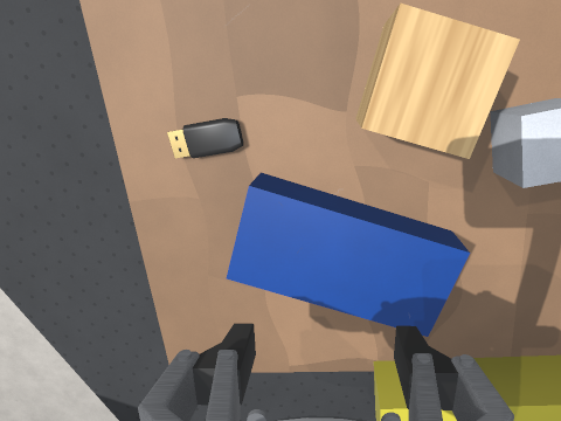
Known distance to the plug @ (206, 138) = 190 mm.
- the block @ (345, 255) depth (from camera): 177 mm
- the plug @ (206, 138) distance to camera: 190 mm
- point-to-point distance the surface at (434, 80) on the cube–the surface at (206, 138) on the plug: 115 mm
